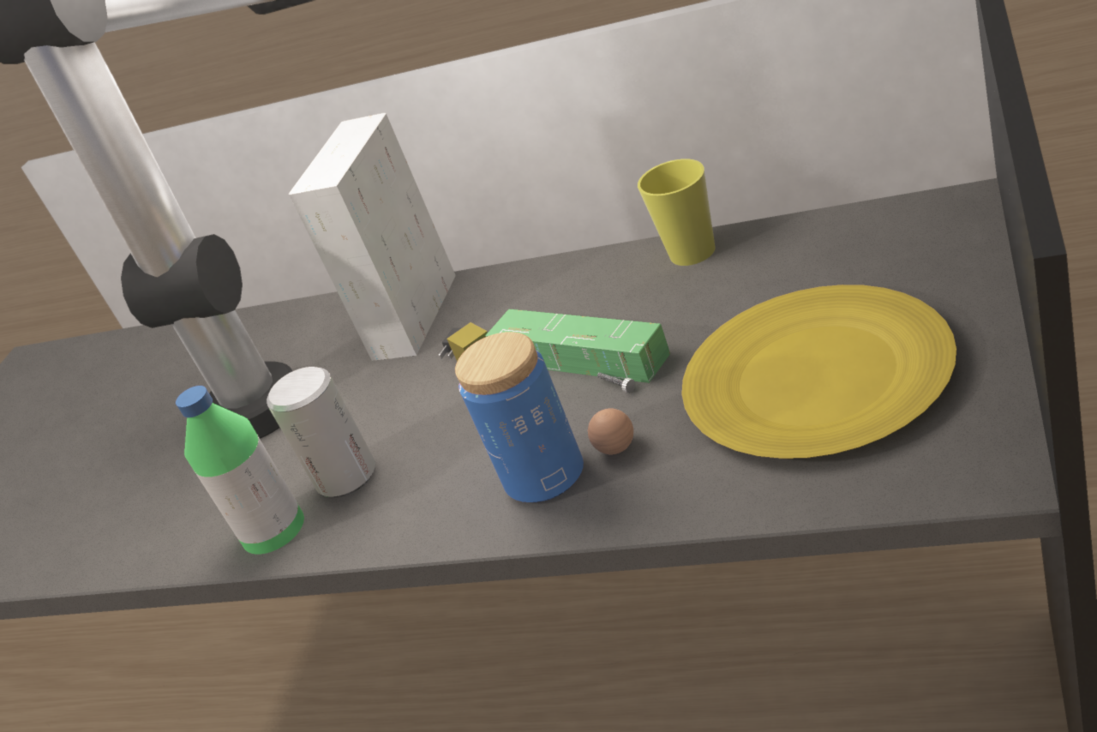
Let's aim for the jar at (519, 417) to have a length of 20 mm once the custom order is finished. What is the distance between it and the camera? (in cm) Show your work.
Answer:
Physical span: about 15.9 cm
Endpoints: (486, 337), (551, 498)
Span in the image = sqrt((551 - 486)^2 + (498 - 337)^2) = 174 px
Focal length: about 1230 px
Distance = focal length * physical span / span in the image = 1230 * 15.9 / 174 = 112.4 cm
